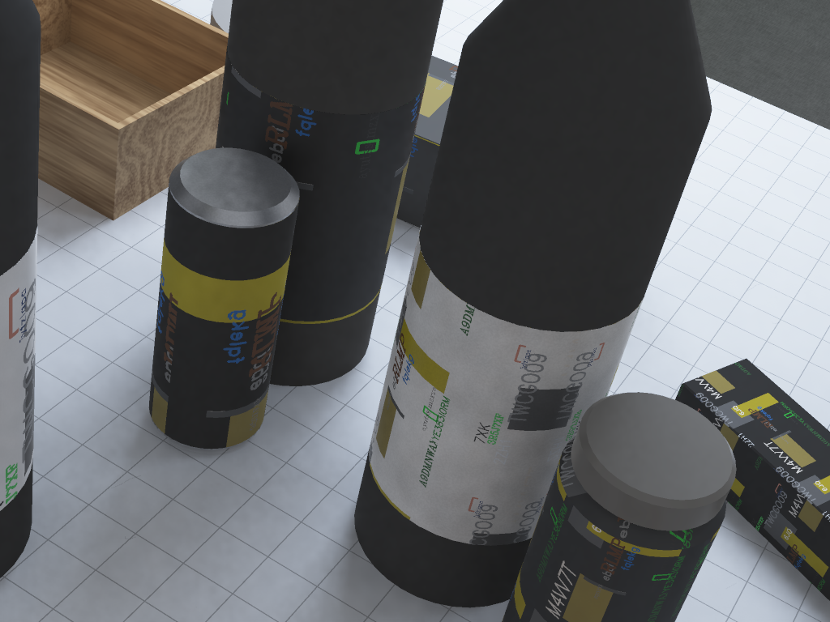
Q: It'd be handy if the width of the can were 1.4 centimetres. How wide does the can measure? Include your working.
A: Depth ≈ 58.7 cm
Edge pixels: (159, 289), (280, 308)
Apparent size = √((280 − 159)² + (308 − 289)²) = 122 px
Focal length ≈ 1390 px
True size = depth × apparent size ÷ focal length = 58.7 × 122 ÷ 1390 = 5.2 cm
